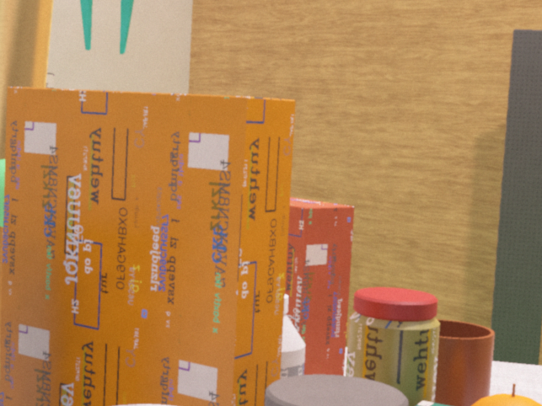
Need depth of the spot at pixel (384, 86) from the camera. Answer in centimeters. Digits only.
395.7

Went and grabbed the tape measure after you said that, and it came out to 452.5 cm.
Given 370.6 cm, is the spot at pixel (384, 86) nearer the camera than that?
No.

